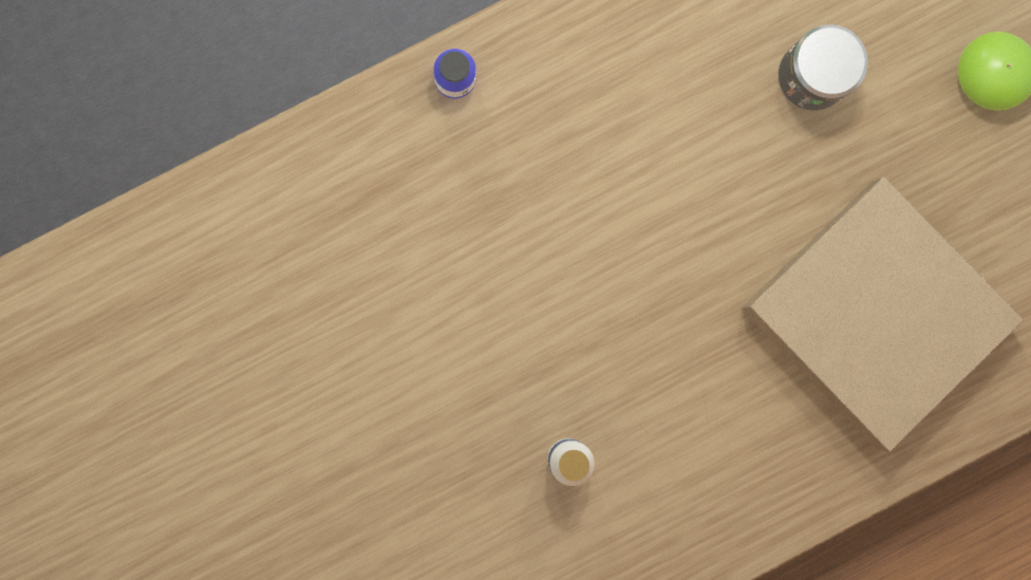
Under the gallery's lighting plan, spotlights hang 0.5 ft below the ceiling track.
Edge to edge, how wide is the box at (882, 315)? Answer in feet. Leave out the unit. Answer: 0.7
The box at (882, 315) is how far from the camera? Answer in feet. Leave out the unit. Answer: 6.7
